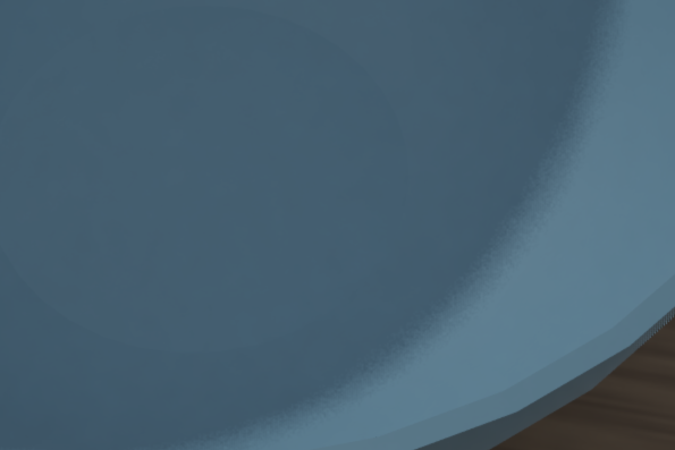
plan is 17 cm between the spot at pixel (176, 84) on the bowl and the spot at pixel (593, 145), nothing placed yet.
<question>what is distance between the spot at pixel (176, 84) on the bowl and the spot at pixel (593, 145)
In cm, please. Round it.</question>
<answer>~8 cm</answer>
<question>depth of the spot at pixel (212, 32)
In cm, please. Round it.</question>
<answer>~31 cm</answer>
